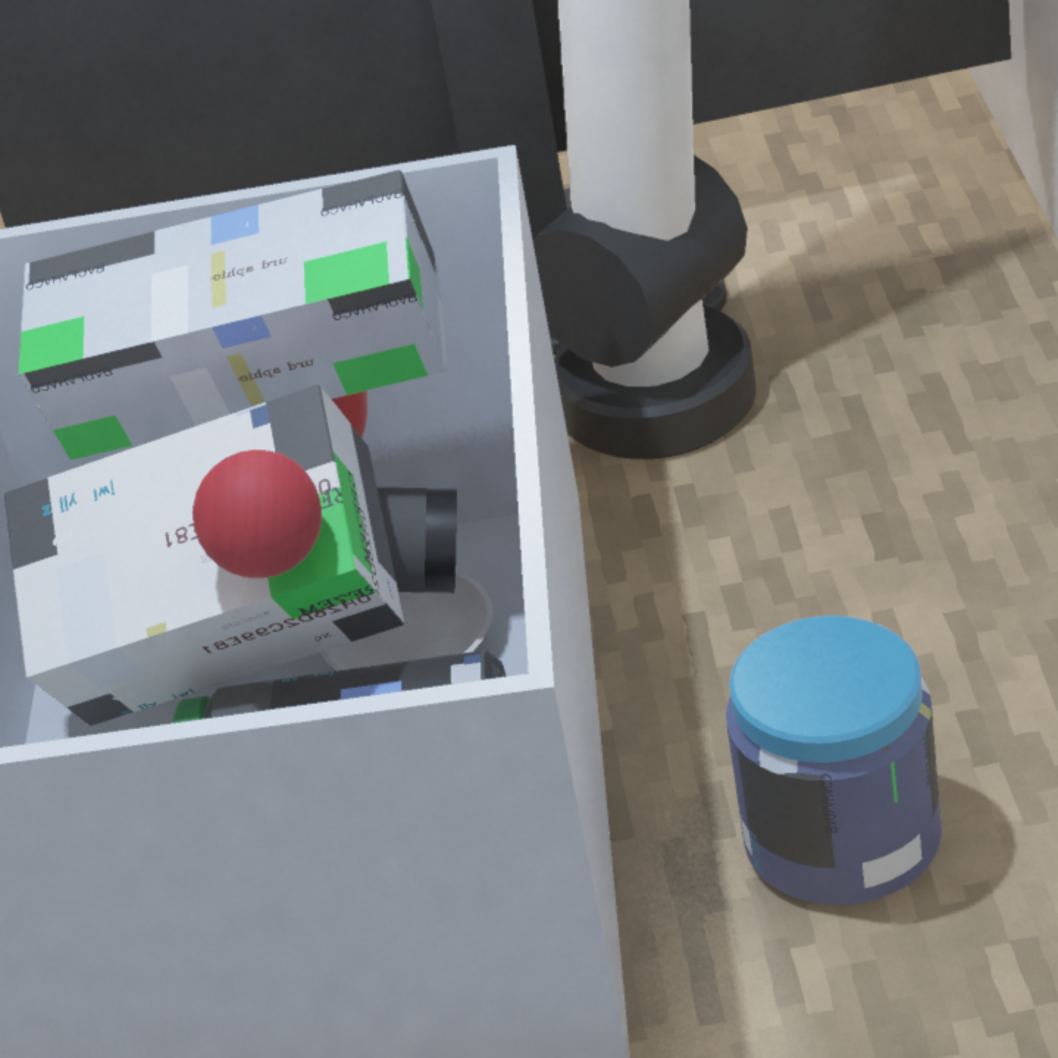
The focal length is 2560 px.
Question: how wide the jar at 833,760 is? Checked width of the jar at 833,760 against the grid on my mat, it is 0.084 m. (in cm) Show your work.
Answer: Actual size ≈ 8.4 cm (your figure)
There's nothing to calculate: the width is 8.4 cm.
